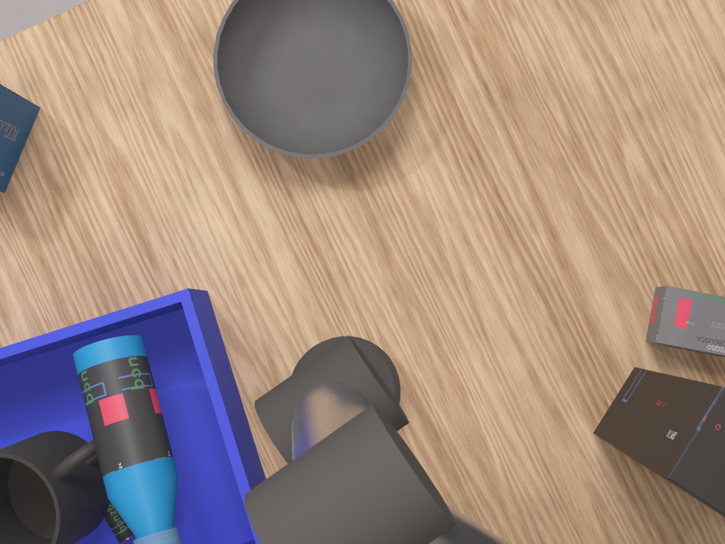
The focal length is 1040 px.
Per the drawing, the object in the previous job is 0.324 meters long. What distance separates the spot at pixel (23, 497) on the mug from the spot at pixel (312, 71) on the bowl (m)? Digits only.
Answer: 0.394
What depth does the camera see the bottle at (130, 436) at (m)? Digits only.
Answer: 0.695
